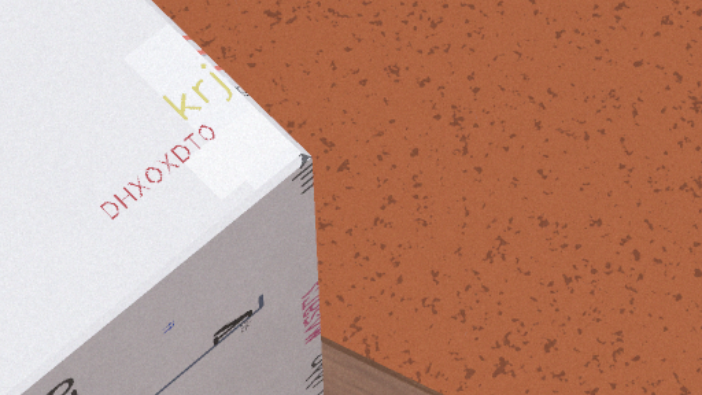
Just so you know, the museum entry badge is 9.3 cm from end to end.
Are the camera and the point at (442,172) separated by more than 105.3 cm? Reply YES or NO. YES.
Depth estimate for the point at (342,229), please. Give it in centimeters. 148.6 cm.
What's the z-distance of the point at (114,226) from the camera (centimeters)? 27.3 cm.
